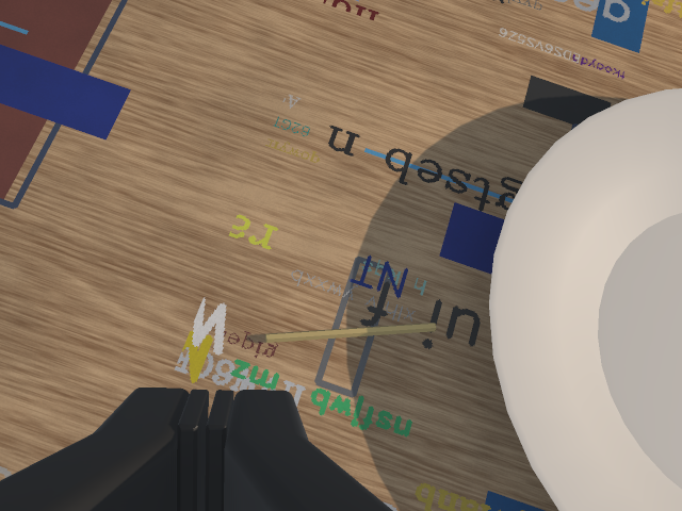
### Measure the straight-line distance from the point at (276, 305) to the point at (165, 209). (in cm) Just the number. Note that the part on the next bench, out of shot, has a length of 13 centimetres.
6

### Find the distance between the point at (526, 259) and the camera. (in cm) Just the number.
37

